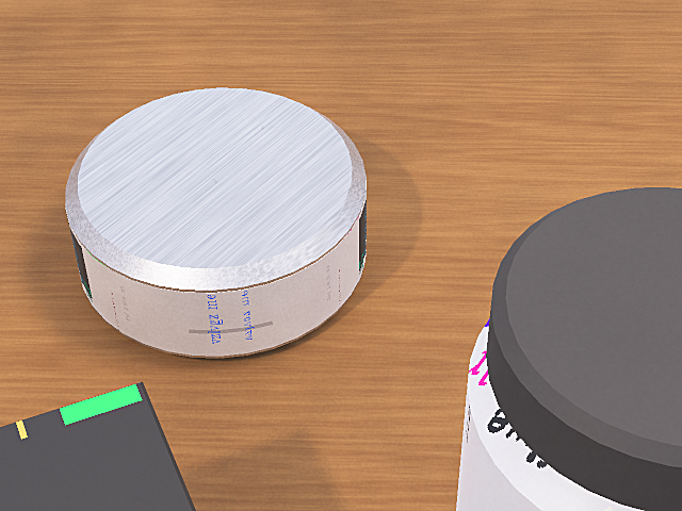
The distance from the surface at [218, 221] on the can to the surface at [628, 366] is 7.4 inches.
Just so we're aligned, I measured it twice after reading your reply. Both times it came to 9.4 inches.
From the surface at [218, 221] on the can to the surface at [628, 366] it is 9.4 inches.
